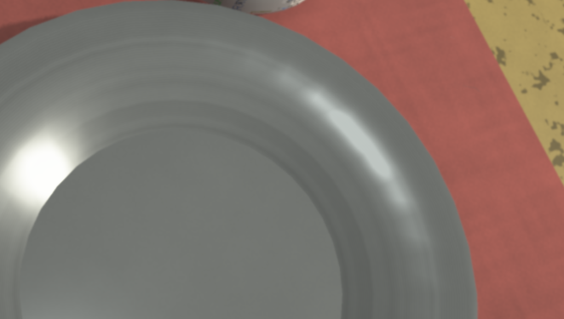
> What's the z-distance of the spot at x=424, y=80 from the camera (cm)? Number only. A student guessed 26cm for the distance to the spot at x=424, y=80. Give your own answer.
23.7
